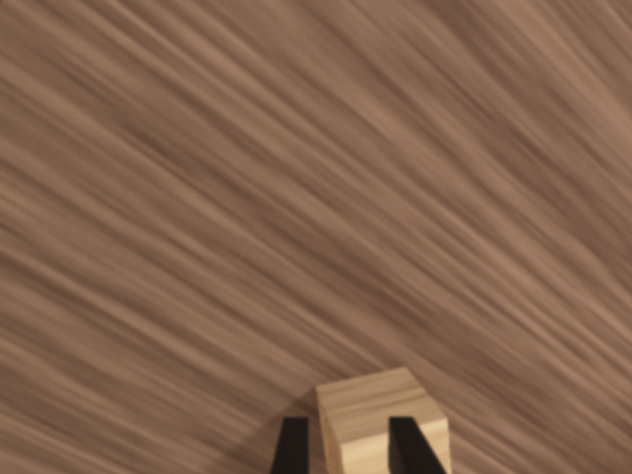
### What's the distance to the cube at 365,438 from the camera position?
It's about 5.6 inches away.

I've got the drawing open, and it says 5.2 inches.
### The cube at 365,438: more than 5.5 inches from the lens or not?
No.

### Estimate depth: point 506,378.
6.9 inches from the camera.

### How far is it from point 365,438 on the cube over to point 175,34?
It comes to 4.7 inches.

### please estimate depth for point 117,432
5.9 inches from the camera.

